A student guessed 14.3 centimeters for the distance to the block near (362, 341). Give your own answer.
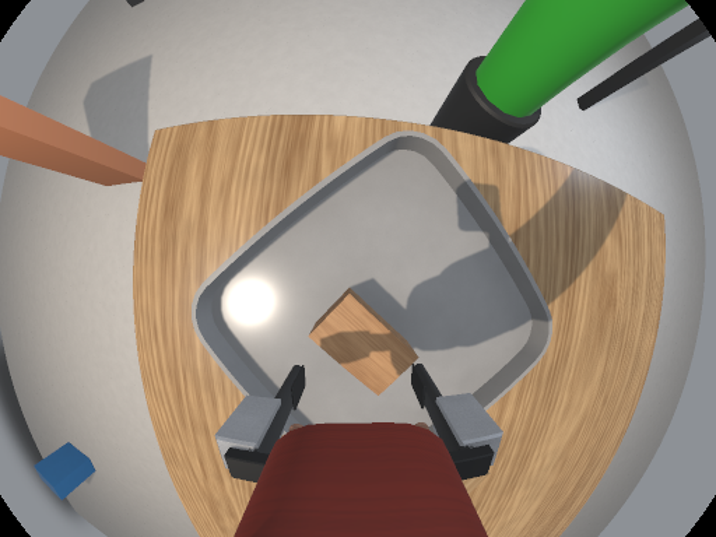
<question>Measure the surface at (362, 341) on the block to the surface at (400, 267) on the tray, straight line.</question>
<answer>6.8 centimeters.</answer>
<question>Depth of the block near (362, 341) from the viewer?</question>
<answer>16.4 centimeters.</answer>
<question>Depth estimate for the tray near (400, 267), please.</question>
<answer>20.3 centimeters.</answer>
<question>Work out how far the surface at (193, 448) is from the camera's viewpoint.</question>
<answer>20.6 centimeters.</answer>
